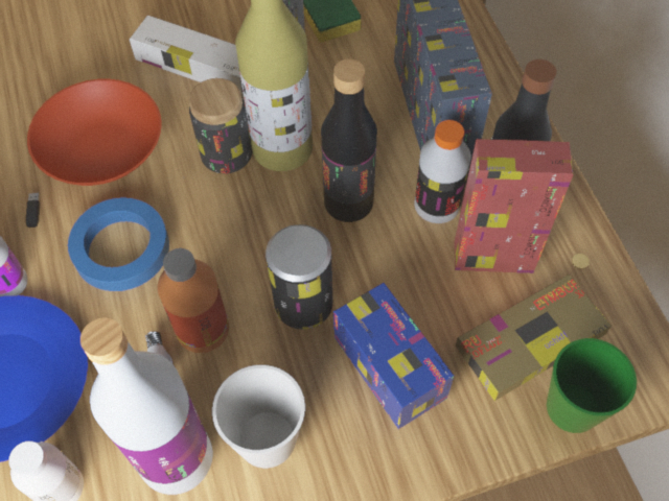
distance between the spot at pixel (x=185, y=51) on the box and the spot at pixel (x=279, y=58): 26cm
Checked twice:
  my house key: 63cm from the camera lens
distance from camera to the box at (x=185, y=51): 109cm
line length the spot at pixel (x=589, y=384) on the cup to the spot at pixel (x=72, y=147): 68cm
